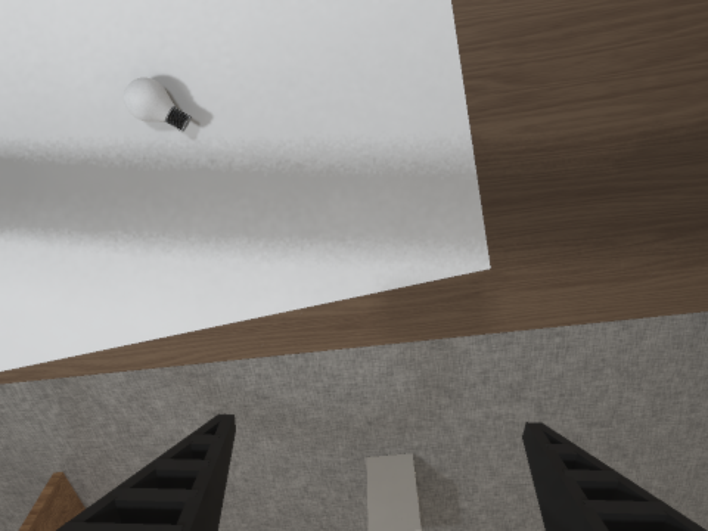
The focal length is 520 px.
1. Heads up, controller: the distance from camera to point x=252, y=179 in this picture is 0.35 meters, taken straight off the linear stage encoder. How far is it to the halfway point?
It works out to 0.175 meters.
